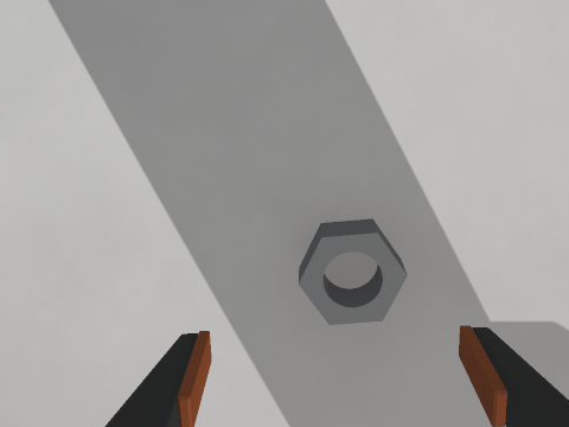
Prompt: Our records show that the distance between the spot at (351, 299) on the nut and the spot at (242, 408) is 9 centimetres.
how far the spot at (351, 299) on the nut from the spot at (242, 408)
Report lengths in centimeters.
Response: 9 cm

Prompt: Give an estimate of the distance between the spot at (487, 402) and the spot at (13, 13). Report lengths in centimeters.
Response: 26.5 cm

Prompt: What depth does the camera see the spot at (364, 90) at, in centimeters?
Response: 30.5 cm

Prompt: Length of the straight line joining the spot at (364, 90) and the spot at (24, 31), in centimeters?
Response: 15.6 cm

